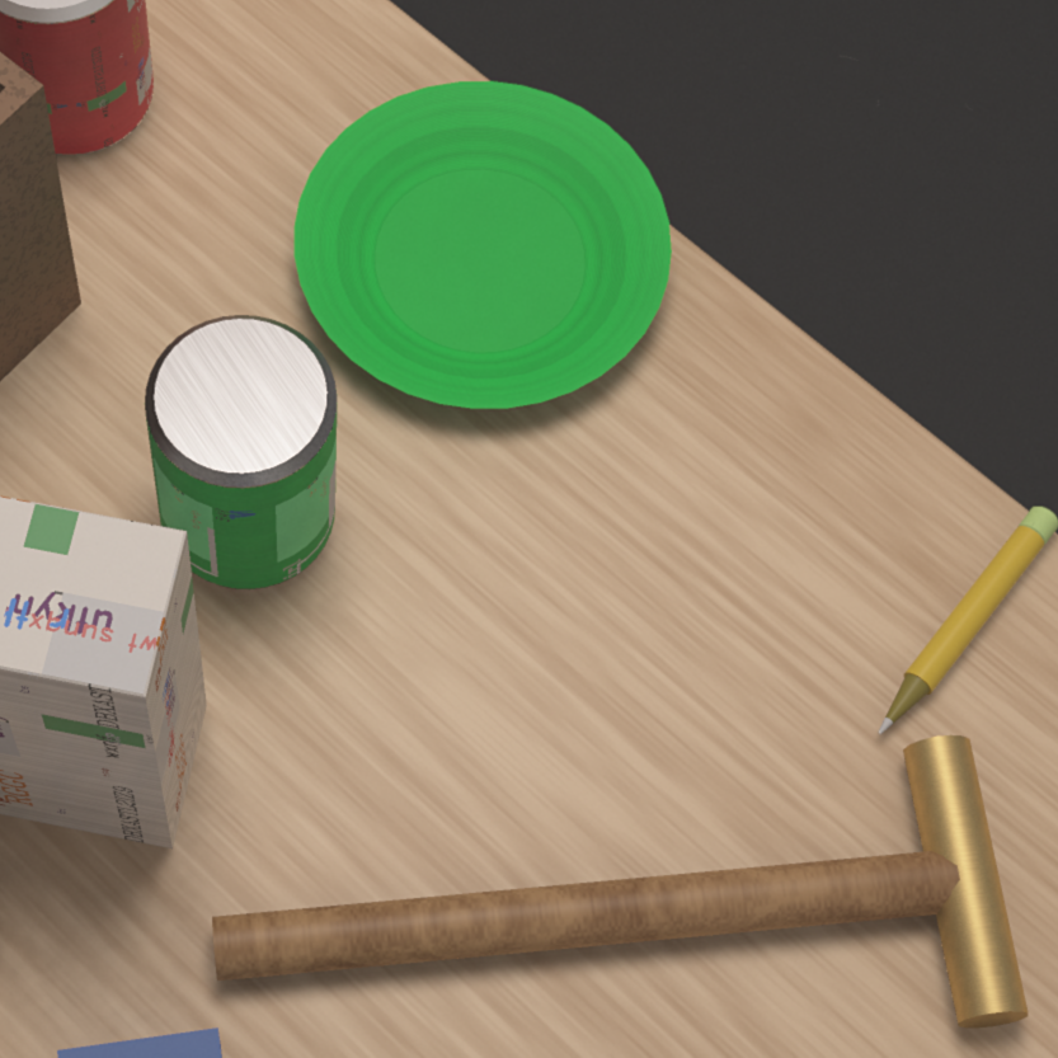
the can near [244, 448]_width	71 mm
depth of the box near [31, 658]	833 mm
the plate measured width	164 mm
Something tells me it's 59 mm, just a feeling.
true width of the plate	164 mm
